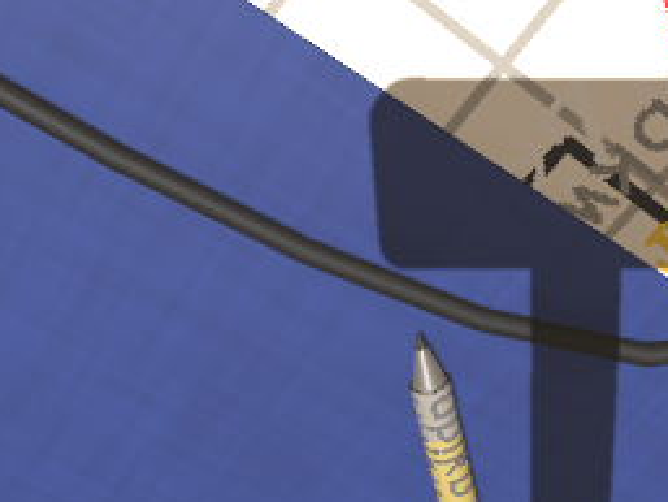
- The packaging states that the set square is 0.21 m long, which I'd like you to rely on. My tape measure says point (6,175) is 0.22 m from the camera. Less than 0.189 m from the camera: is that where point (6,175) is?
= no
